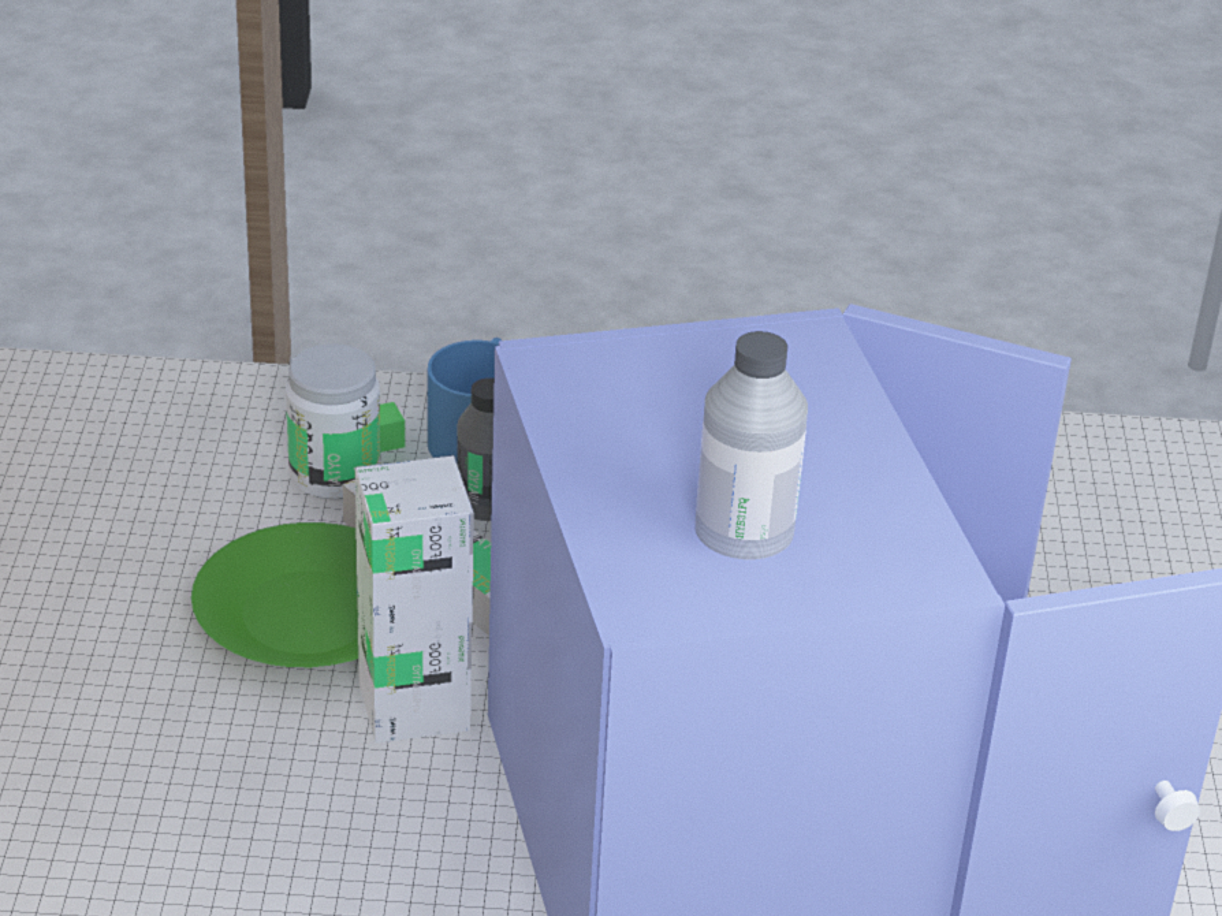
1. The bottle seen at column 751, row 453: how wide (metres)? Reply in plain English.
Around 0.06m, I'd say.
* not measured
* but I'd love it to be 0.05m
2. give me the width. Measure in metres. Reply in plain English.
My estimate is 0.06m.
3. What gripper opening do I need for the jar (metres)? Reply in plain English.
I'd say 0.07m.
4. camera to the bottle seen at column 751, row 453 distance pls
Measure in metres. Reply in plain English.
Depth: 1.5m.
